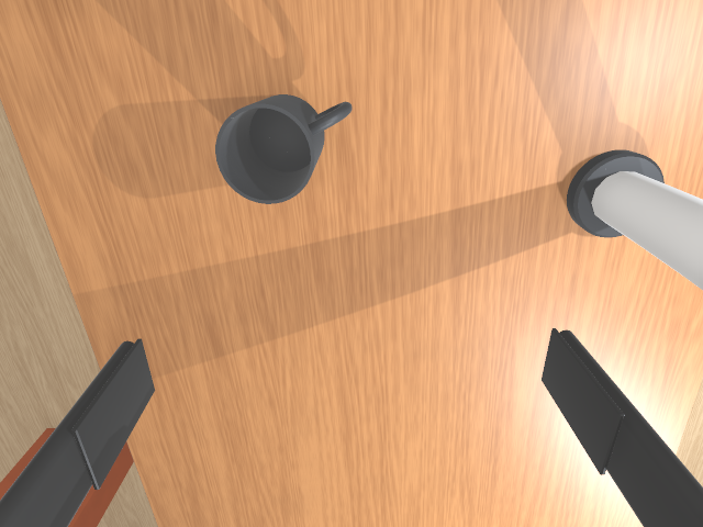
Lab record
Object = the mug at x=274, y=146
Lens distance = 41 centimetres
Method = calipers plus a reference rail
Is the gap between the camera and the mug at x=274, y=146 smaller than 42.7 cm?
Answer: Yep
